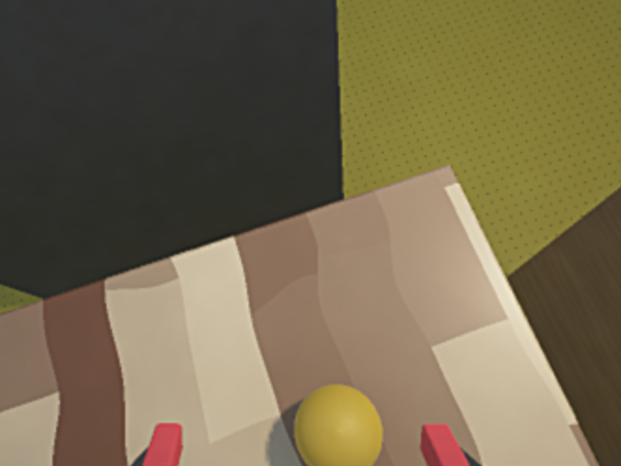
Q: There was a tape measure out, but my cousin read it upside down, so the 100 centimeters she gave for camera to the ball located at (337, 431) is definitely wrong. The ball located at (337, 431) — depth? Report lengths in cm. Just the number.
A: 23.3
